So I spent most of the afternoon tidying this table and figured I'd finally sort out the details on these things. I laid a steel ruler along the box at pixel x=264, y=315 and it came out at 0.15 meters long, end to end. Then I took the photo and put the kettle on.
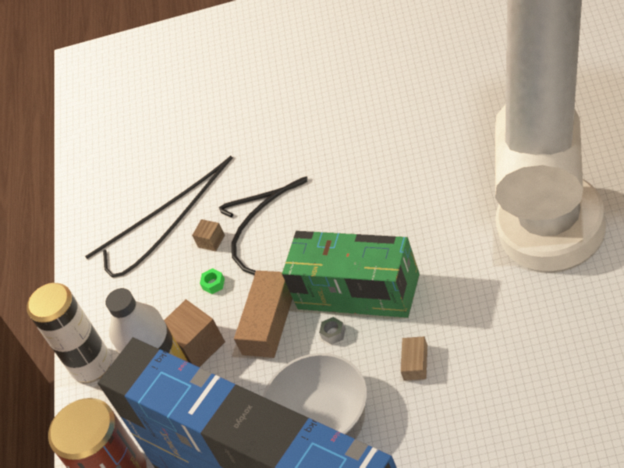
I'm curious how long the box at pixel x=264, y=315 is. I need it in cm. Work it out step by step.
Actual size: about 15.0 cm (from the question)
So the length is 15.0 cm.
